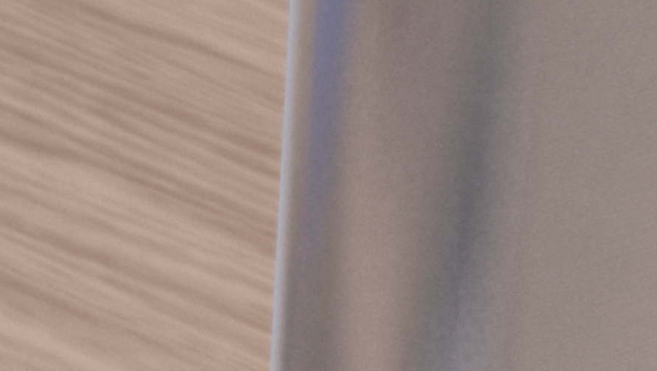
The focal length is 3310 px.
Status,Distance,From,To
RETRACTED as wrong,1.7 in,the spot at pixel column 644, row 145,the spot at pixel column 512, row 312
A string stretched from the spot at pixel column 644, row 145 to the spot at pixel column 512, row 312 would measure 1.4 in.
